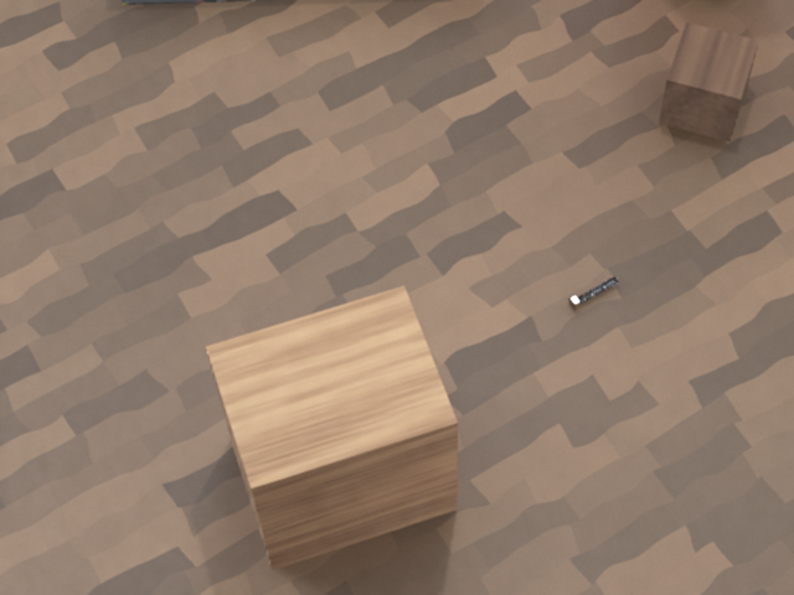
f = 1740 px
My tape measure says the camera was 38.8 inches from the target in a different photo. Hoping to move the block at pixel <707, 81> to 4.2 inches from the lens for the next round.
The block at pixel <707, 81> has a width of 1.1 inches.
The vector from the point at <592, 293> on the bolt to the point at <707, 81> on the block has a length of 3.5 inches.
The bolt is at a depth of 24 inches.
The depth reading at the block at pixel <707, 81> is 24.6 inches.
